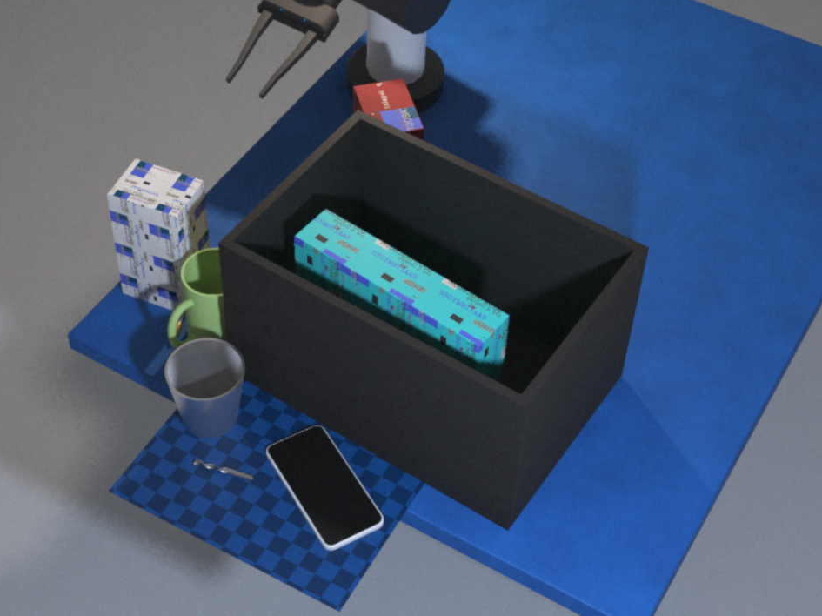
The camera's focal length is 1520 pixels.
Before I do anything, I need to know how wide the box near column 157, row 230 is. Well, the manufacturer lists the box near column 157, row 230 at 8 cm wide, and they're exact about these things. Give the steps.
Physical size = 8.0 cm (from the question)
No estimate is needed, so the answer is 8.0 cm.
